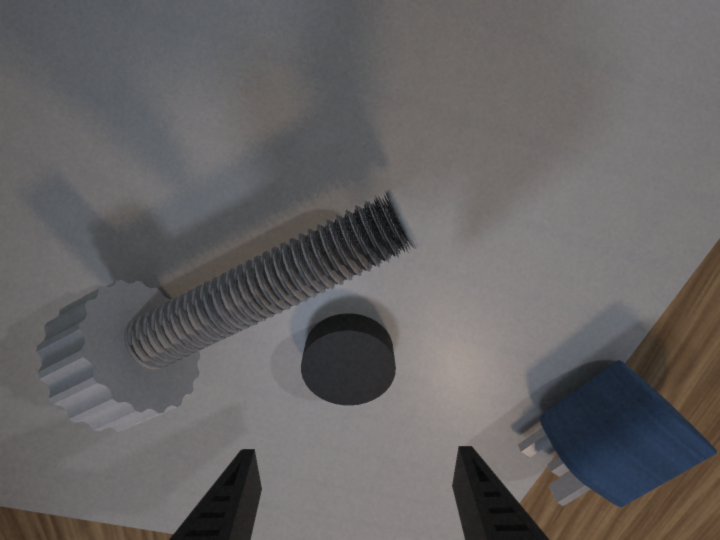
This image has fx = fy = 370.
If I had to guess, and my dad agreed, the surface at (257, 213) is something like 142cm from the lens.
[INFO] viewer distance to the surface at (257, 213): 13cm.
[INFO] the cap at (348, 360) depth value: 15cm.
